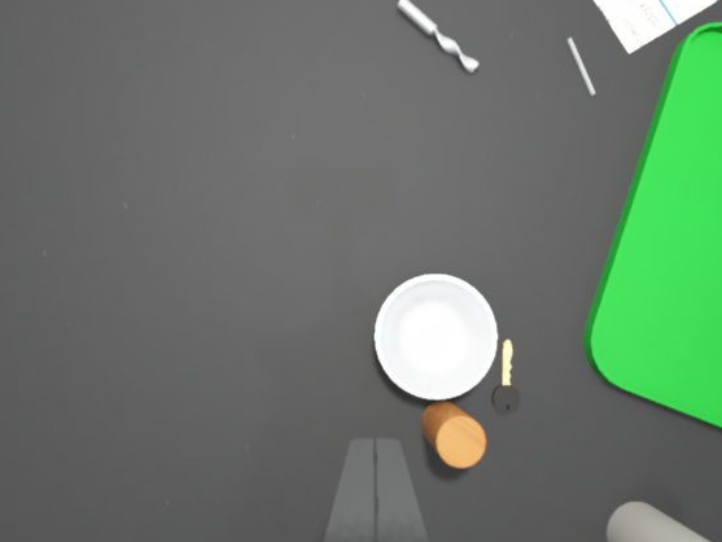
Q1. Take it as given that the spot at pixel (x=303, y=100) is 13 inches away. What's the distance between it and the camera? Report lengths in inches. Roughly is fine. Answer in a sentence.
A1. No need to estimate: it's 13 inches.

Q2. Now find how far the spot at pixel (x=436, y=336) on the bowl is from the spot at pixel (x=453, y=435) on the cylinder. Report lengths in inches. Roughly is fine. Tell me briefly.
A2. Straight line: 3 inches.

